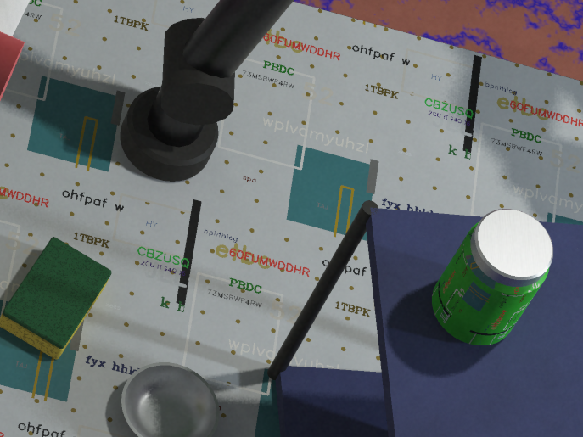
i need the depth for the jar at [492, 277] 9.9 feet or so.
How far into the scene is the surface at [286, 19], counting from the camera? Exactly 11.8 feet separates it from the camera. 11.8 feet, as you mentioned.
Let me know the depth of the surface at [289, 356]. It's 11 feet away.
